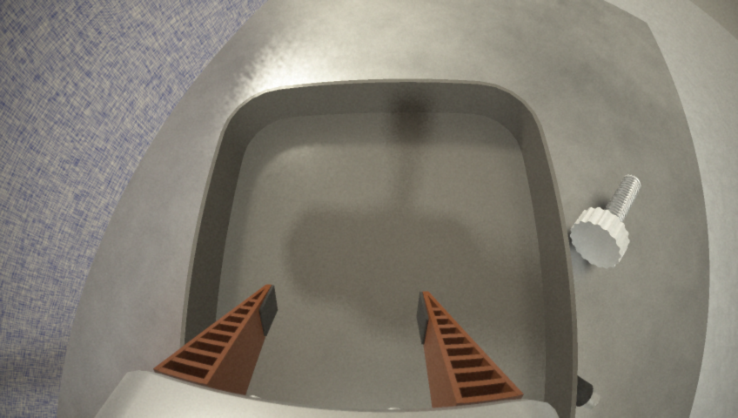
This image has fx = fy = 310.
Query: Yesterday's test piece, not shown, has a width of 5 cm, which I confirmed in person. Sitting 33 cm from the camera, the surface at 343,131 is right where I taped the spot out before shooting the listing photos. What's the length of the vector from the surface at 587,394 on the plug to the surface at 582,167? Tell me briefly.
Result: I get 25 cm.
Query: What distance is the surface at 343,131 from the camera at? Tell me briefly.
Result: It's 33 cm, as stated.
